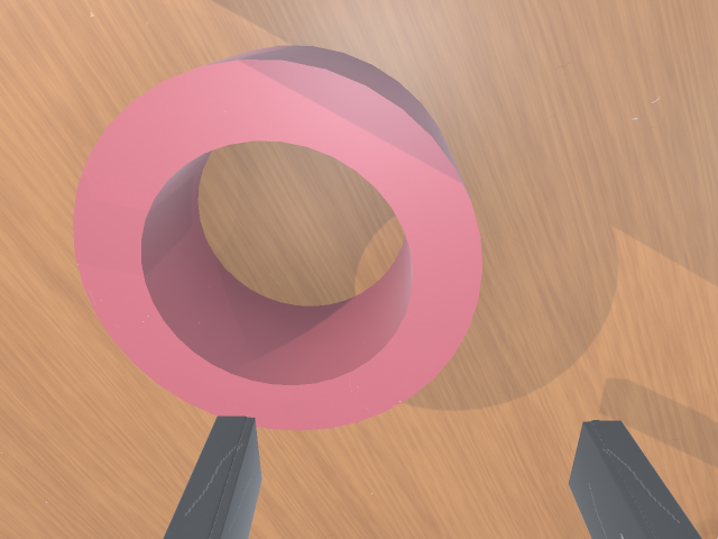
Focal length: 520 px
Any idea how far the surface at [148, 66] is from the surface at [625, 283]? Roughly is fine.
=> ~0.18 meters.
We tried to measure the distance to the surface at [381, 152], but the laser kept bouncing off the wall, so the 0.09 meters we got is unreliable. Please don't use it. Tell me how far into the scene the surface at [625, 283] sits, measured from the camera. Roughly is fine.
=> ~0.19 meters.
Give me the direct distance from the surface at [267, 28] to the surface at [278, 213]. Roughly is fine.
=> ~0.06 meters.
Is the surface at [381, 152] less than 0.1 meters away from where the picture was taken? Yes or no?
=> No.
